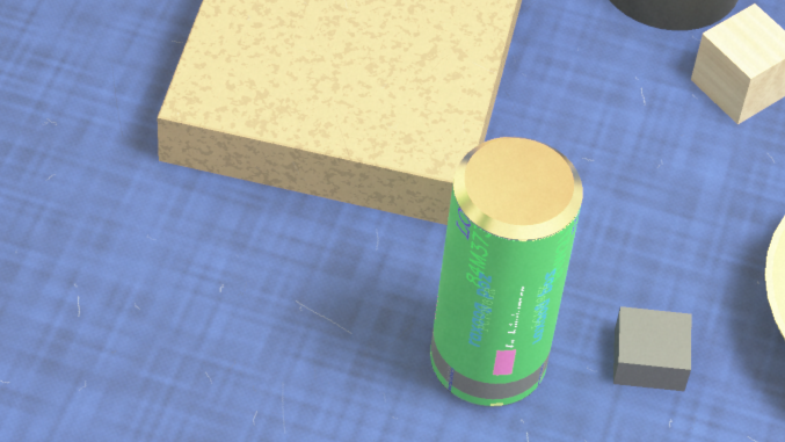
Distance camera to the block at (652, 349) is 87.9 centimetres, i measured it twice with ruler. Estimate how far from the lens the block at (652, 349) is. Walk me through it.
Distance = 87.9 cm (as stated)
There's nothing to calculate: the depth is 87.9 cm.
